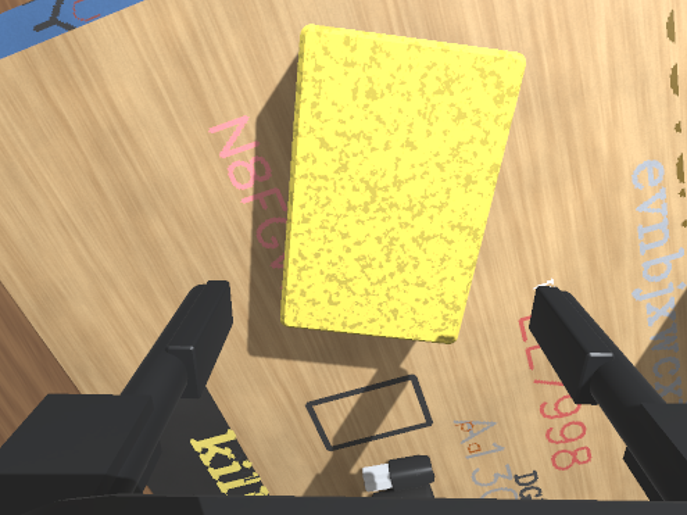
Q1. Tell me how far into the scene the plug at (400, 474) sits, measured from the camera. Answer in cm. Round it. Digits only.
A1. 26

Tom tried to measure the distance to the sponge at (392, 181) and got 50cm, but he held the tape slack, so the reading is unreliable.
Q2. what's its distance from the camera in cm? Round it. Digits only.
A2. 17

